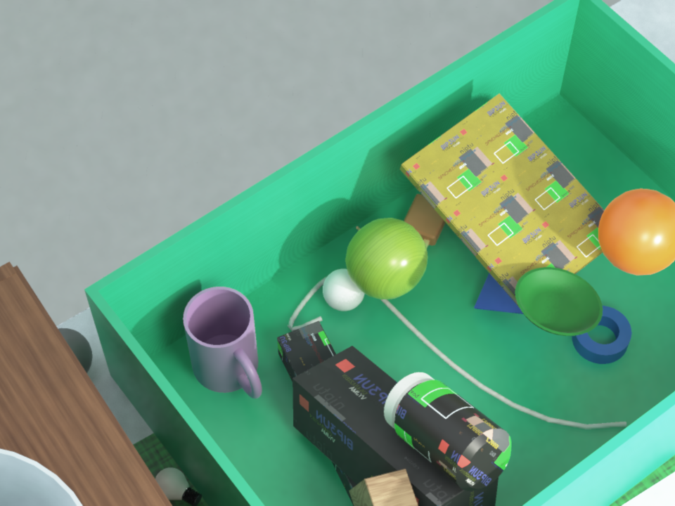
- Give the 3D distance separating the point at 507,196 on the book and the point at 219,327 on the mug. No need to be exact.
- about 0.3 metres
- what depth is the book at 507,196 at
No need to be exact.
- about 1.4 metres
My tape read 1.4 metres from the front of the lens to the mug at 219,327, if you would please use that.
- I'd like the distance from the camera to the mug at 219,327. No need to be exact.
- 1.4 metres
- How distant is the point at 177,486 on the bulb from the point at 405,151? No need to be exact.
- about 0.4 metres
